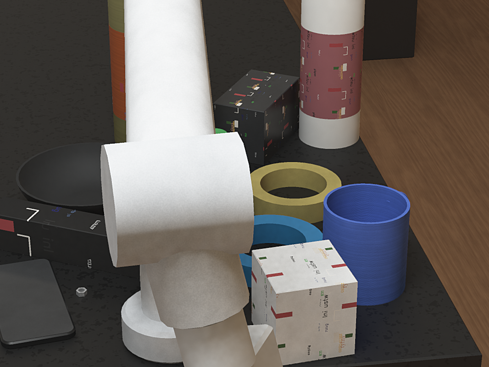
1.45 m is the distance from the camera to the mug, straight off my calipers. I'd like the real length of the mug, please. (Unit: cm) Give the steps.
Distance ≈ 145.0 cm (from the question)
Edges: (363, 305), (367, 184)
Size in the image = sqrt((367 - 363)^2 + (305 - 184)^2) = 121 px
Focal length ≈ 1330 px
Actual size = distance * size in the image / focal length = 145.0 * 121 / 1330 = 13.2 cm
